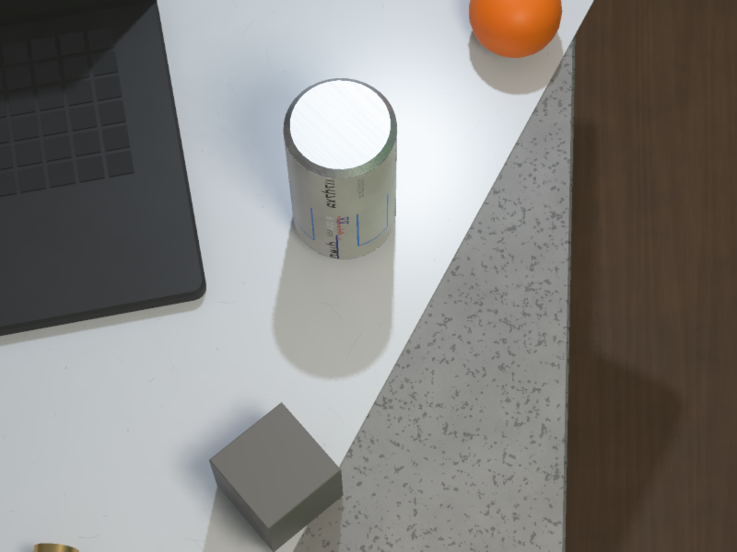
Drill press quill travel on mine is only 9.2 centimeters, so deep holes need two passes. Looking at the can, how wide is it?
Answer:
about 6.4 centimeters
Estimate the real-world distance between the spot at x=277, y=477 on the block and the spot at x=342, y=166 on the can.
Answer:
about 18 centimeters
